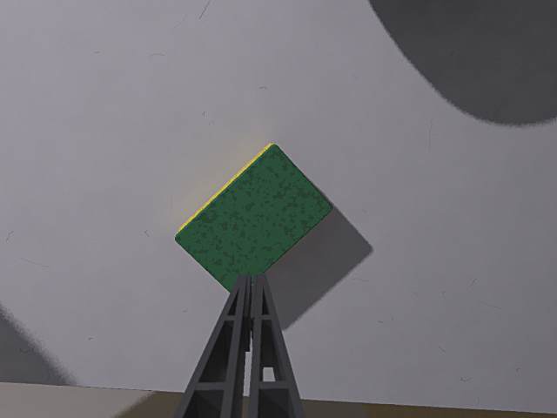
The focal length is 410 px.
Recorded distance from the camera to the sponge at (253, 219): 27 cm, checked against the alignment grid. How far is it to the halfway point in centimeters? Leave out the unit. 13.5
